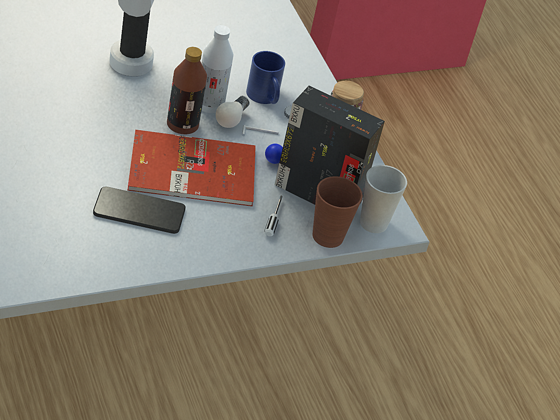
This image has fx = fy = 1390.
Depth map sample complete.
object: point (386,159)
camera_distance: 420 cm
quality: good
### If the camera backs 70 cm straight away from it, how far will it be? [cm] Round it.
That would be 490 cm.

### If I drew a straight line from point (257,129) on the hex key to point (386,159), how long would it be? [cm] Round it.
A straight line from point (257,129) on the hex key to point (386,159) would be 129 cm long.

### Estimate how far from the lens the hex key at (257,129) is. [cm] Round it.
The z-distance from the camera to the hex key at (257,129) is 296 cm.

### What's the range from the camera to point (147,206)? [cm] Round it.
The scene depth at point (147,206) is 273 cm.

